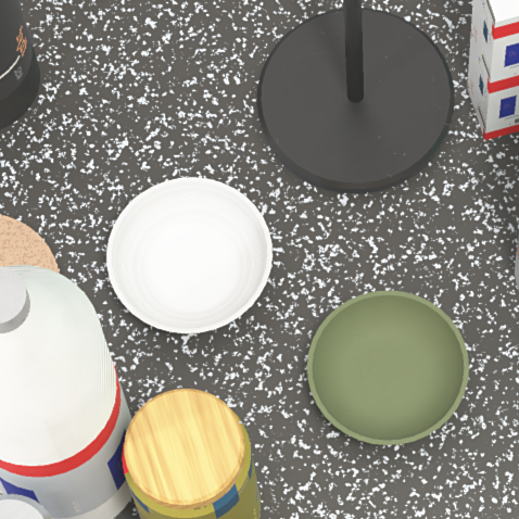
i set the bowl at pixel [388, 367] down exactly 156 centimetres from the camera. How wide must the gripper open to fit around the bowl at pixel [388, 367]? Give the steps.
Distance from the camera: about 156.0 cm (given)
Opposite edges: (332, 312), (443, 422)
Apparent span = sqrt((443 - 332)^2 + (422 - 312)^2) = 156 px
Focal length: about 2590 px
Physical span = distance from the camera * apparent span / focal length = 156.0 * 156 / 2590 = 9.4 cm
